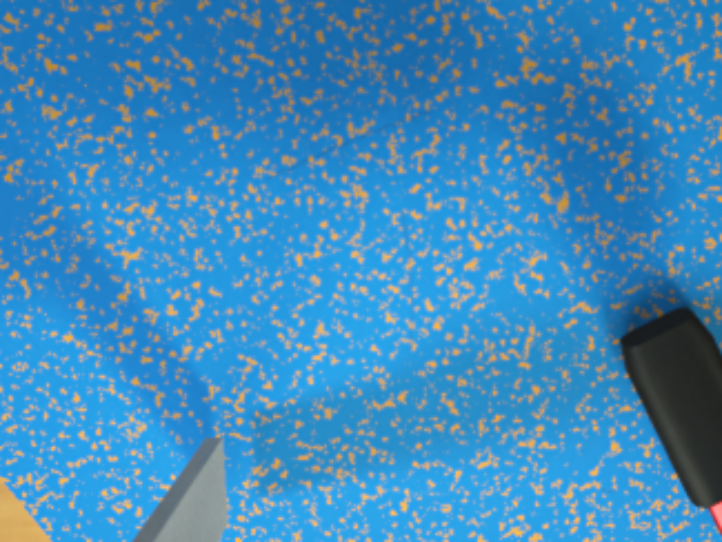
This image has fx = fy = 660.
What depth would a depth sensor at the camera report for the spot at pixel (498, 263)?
0.128 m

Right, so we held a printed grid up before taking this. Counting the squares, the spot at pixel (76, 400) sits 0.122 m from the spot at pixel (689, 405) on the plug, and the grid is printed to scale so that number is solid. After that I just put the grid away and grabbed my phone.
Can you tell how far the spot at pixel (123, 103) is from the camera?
0.127 m

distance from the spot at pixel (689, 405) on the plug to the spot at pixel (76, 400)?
0.122 m

